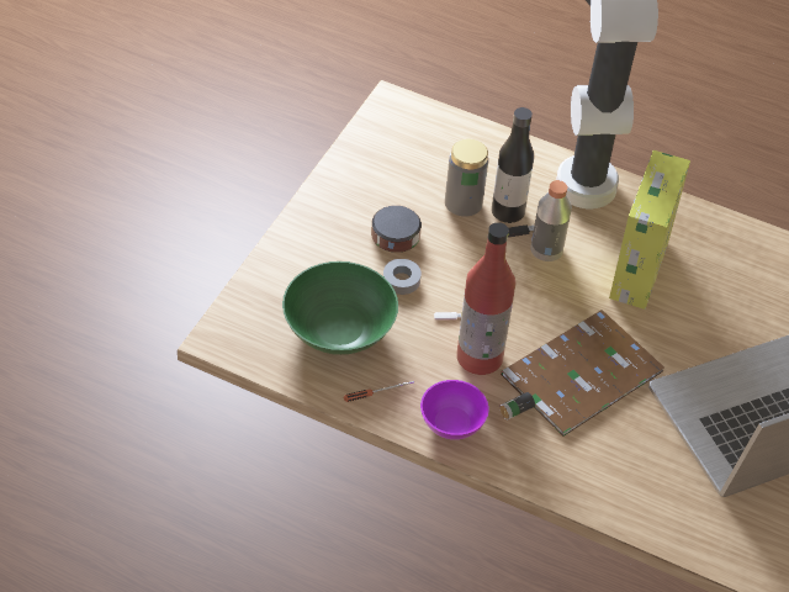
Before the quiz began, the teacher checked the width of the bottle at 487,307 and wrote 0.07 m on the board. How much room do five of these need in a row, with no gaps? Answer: 0.35 m
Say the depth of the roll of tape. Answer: about 2.57 m
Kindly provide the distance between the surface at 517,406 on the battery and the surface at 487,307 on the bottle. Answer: about 0.16 m
